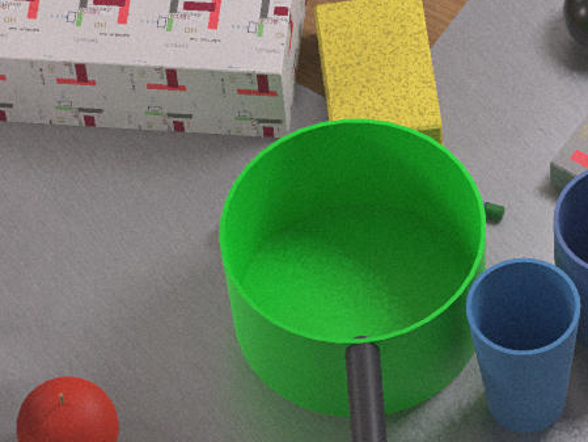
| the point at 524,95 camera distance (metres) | 3.1 |
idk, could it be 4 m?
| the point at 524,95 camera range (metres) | 3.1 |
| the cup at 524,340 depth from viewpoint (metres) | 2.9 |
